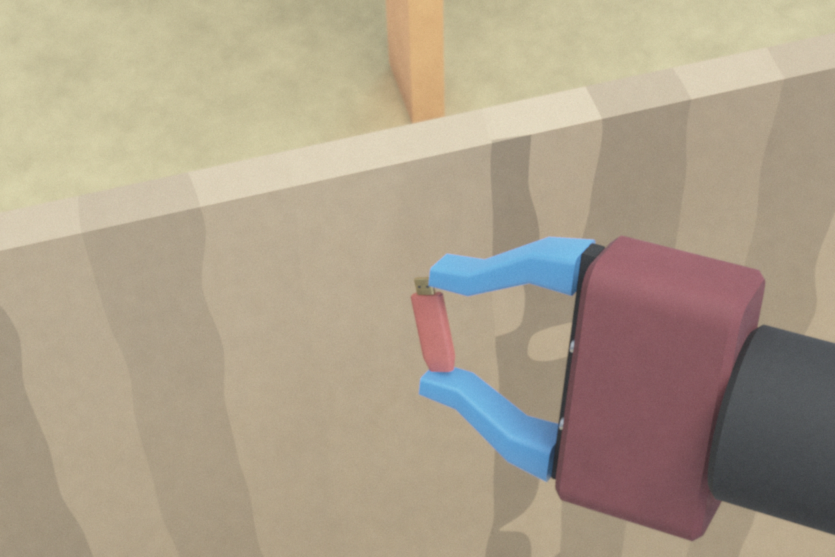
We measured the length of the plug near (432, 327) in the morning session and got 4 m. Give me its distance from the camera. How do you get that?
4 m can't be right, so I'll go by the picture.
Real span ~ 4.0 cm
Opposite edges: (423, 277), (442, 371)
Span in pixels = sqrt((442 - 423)**2 + (371 - 277)**2) = 96 px
Focal length ~ 1630 px
Distance = focal length * real span / span in pixels = 1630 * 4.0 / 96 = 67.9 cm
